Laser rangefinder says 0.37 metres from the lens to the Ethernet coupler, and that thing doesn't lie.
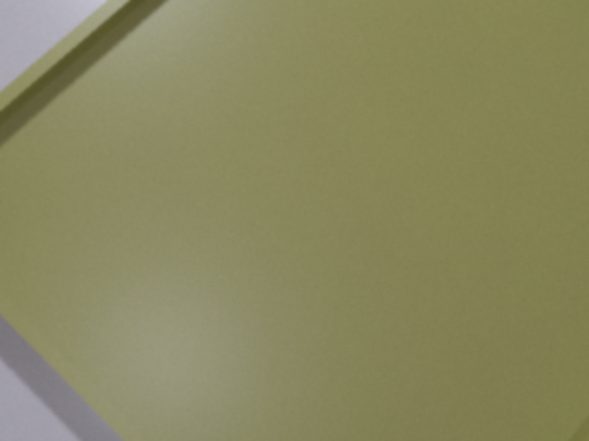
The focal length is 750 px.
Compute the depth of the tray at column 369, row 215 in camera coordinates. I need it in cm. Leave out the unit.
23.1
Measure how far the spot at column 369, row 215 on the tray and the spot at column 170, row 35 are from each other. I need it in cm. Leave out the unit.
8.2
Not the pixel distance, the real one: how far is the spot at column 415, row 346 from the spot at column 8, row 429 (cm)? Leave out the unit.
11.9
